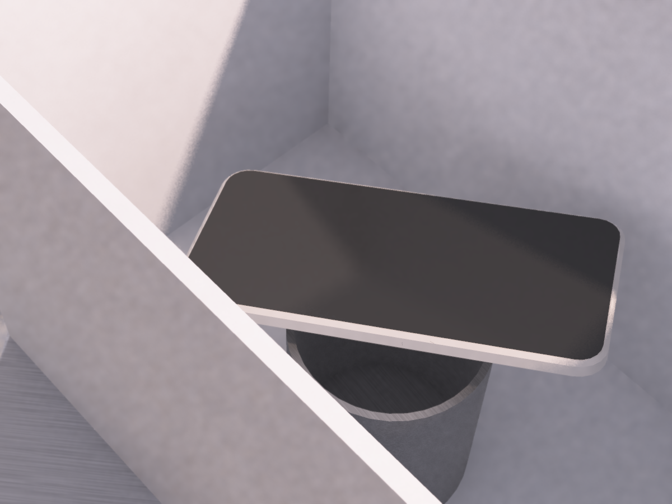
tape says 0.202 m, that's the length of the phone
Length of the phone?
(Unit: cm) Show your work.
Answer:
Real size: about 20.2 cm (as stated)
Answer: 20.2 cm
